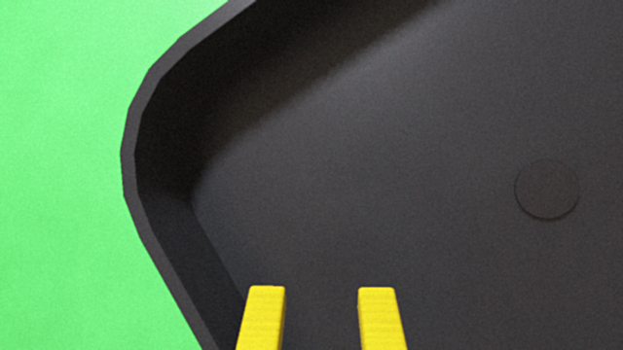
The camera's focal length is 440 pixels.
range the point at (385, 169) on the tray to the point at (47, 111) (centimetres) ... 17.8
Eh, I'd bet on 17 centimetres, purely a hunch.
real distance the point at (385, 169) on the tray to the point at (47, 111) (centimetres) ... 17.8
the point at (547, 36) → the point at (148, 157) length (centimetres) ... 17.1
